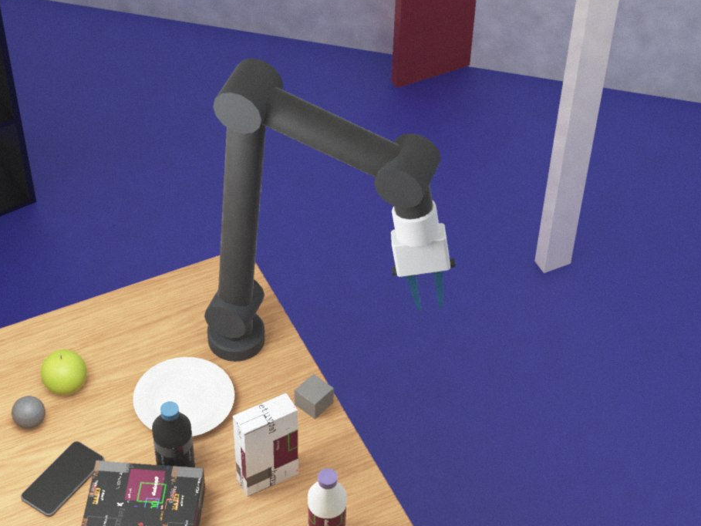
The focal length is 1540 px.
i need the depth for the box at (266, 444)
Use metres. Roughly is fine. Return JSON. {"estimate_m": 2.5}
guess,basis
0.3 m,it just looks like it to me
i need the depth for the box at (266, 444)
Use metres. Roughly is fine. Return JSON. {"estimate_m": 2.5}
